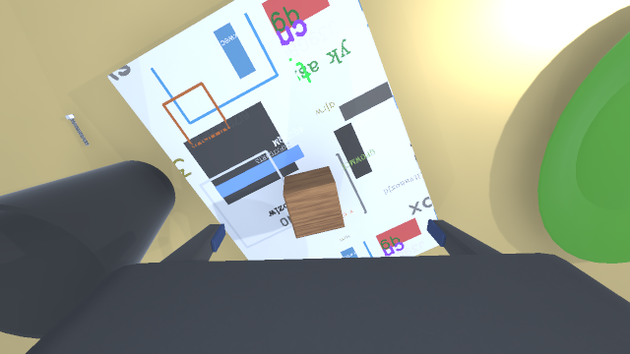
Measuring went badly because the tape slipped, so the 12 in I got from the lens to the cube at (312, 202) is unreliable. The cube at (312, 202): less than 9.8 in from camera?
Yep
